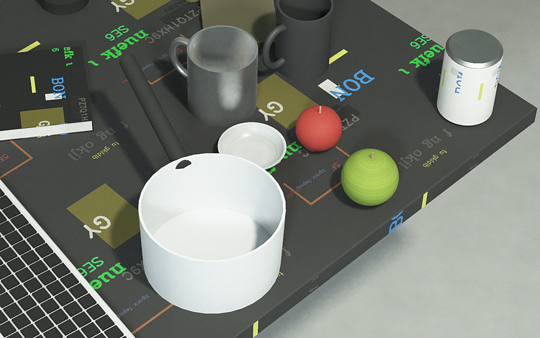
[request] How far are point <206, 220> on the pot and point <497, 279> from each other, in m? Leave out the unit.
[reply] 0.91
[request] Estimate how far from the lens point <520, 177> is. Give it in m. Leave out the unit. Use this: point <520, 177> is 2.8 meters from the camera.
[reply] 2.8
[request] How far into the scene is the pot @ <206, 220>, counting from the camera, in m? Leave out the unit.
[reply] 1.85
